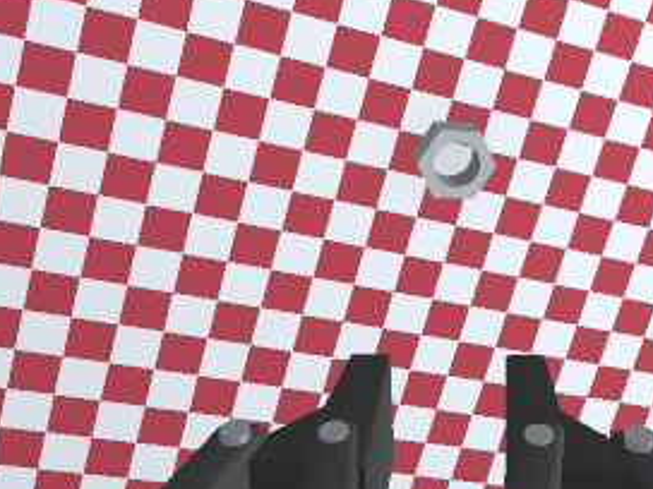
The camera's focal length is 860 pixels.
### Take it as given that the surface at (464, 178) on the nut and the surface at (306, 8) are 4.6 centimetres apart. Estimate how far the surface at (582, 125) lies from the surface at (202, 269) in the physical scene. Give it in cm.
~8.3 cm

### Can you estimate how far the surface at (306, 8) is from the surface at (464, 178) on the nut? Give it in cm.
4.6 cm

